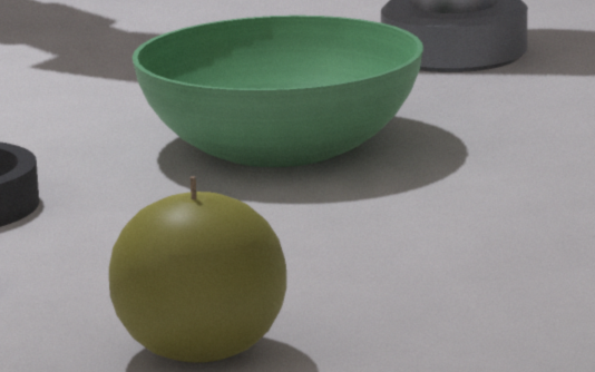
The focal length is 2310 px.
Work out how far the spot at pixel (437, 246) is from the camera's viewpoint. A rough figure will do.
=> Approximately 47 inches.
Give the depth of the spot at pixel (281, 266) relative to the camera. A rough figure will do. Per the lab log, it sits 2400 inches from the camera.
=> 2400 inches can't be right. It looks like about 41 inches.
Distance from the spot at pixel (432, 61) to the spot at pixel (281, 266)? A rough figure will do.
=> Approximately 19 inches.
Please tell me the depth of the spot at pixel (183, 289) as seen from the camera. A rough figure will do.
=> Approximately 40 inches.
